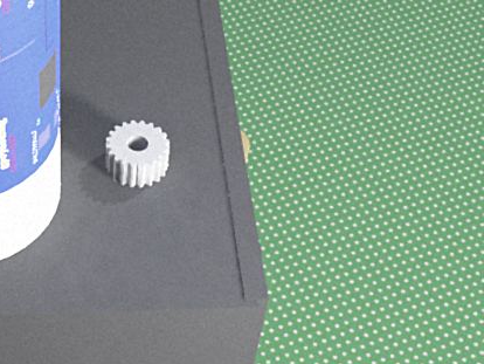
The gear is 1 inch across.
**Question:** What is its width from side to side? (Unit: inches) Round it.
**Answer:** 1

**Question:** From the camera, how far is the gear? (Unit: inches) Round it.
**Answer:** 20

